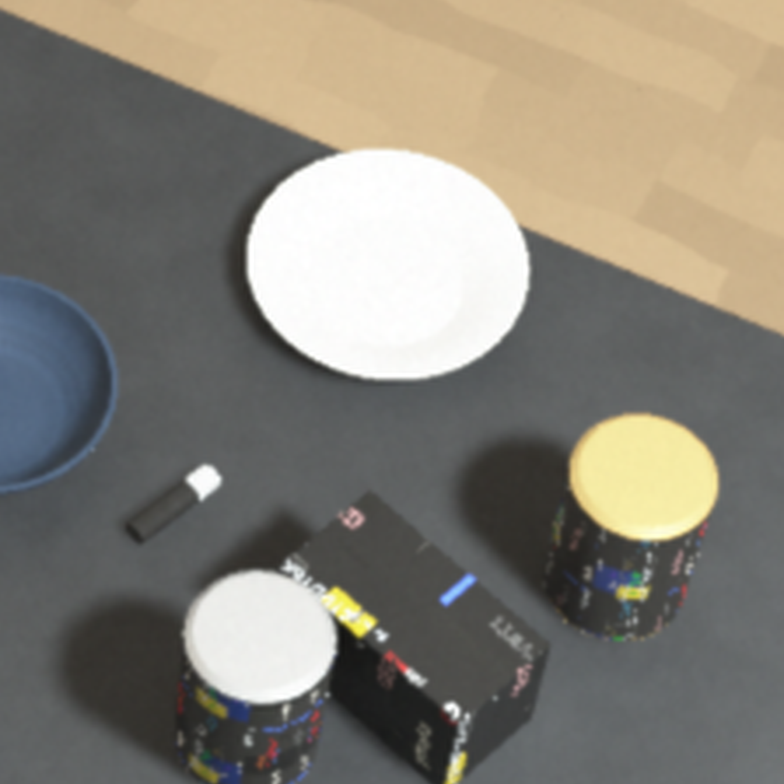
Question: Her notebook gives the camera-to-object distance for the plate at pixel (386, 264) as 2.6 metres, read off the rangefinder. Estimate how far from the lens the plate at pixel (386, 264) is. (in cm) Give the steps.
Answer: Depth ≈ 260.0 cm (as stated)
There's nothing to calculate: the depth is 260.0 cm.
